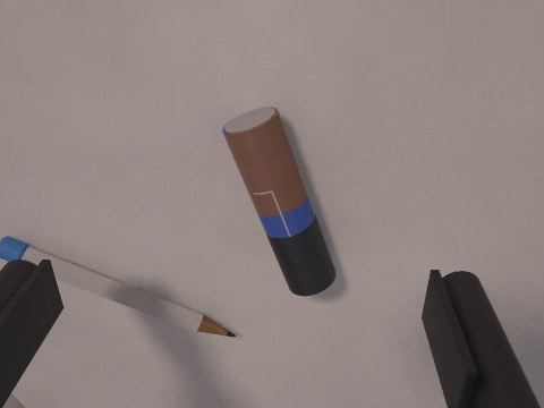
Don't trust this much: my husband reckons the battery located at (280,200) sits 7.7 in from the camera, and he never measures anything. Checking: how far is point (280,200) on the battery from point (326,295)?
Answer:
2.3 in
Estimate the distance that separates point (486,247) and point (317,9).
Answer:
4.1 in or so.
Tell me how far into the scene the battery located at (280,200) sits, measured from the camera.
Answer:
Around 6.1 in.
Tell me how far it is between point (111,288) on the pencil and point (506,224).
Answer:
5.9 in or so.
